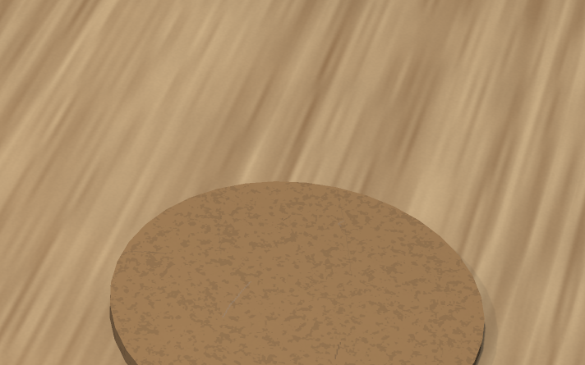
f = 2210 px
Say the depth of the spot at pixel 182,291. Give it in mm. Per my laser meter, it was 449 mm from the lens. 449
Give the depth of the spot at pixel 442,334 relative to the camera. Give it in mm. 446
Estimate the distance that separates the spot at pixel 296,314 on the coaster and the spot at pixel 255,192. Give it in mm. 39
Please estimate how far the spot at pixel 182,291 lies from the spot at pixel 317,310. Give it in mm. 28
